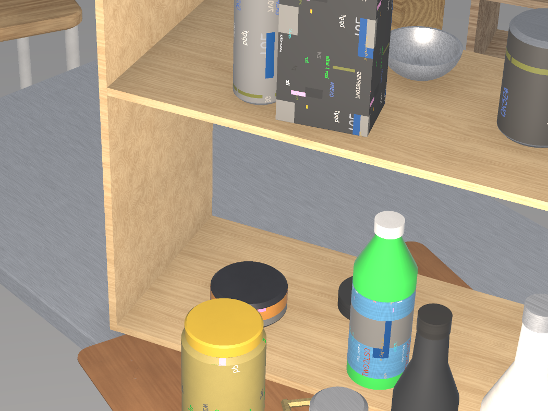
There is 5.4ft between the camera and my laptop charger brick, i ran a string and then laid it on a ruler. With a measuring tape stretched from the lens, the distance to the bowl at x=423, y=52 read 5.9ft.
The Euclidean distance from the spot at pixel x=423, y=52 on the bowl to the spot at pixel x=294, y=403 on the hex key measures 1.5ft.
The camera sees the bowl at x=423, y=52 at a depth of 5.9ft.
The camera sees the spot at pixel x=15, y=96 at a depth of 7.9ft.
